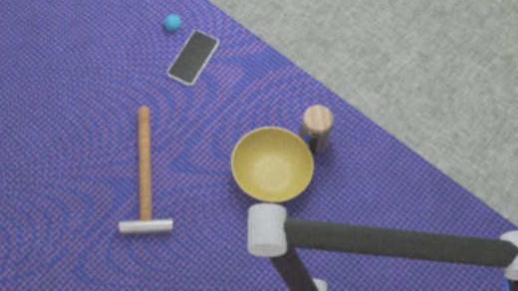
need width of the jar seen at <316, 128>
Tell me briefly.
Roughly 0.07 meters.

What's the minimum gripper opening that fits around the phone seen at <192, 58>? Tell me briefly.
Roughly 0.07 meters.

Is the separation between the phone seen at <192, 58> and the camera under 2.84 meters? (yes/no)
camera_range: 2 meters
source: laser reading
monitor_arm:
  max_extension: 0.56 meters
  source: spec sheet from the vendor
yes

